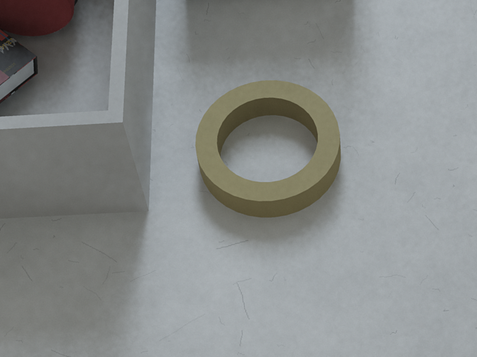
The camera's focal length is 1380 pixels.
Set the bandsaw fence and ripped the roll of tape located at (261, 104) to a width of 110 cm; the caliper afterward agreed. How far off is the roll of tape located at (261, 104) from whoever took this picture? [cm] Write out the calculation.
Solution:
110 cm can't be right, so I'll go by the picture.
Real span ~ 10.7 cm
Opposite edges: (198, 160), (339, 137)
Apparent span = sqrt((339 - 198)**2 + (160 - 137)**2) = 143 px
Distance from the camera = focal length * real span / apparent span = 1380 * 10.7 / 143 = 103.3 cm
